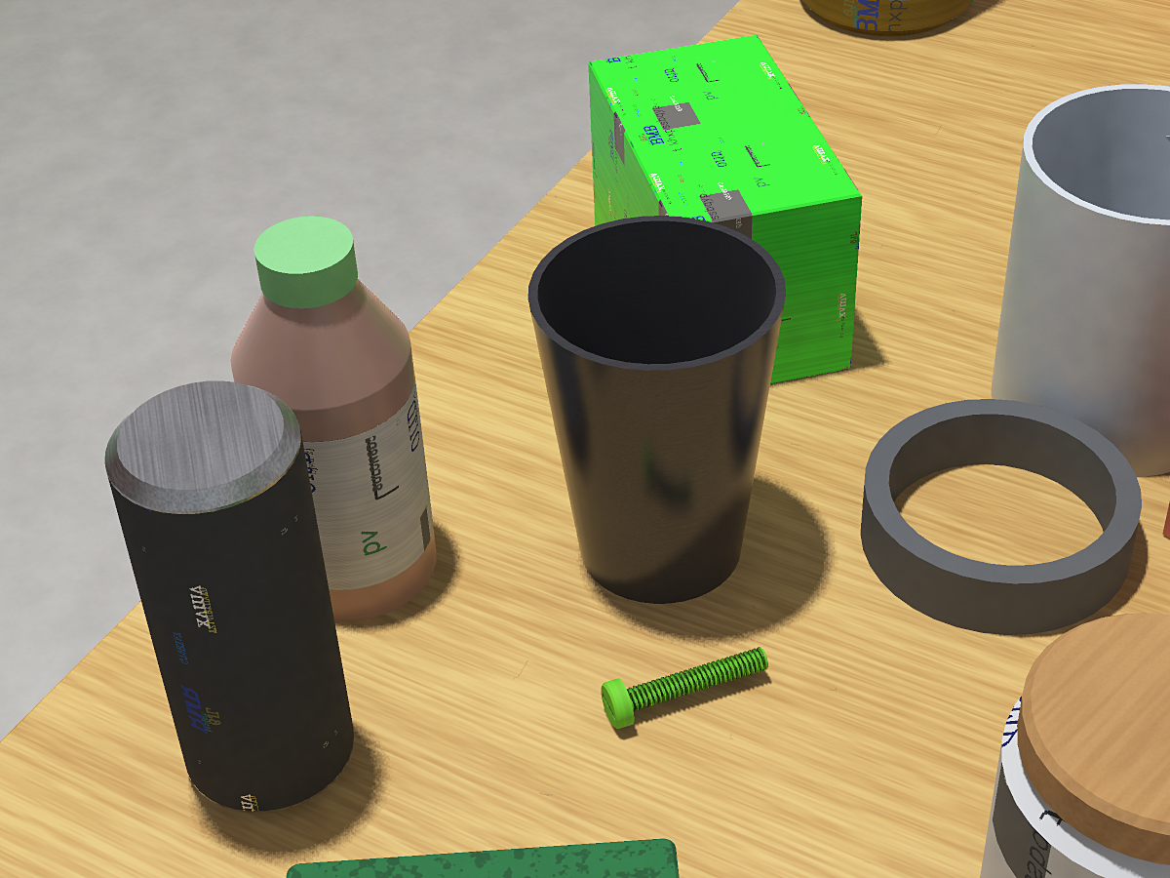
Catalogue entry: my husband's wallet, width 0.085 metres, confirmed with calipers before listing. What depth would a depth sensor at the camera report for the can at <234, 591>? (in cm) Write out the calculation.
True size ≈ 5.1 cm
Edges: (147, 620), (325, 572)
Size in pixels = √((325 − 147)² + (620 − 572)²) = 184 px
Focal length ≈ 1930 px
Distance from the camera = focal length × true size ÷ size in pixels = 1930 × 5.1 ÷ 184 = 53.5 cm
